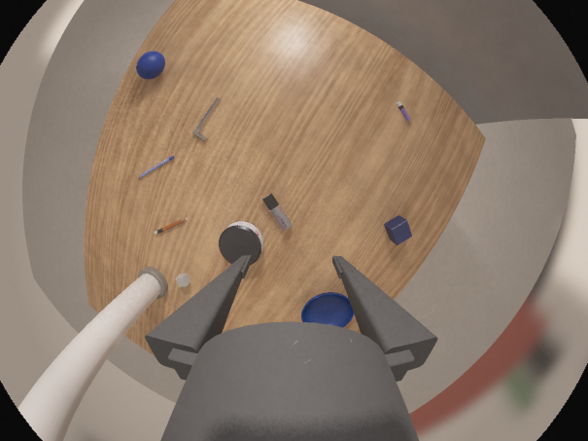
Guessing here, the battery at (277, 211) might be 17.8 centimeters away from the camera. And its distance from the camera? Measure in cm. around 36.8 centimeters
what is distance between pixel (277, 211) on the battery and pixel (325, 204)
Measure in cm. around 9.1 centimeters
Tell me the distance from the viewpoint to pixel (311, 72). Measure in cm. around 31.7 centimeters
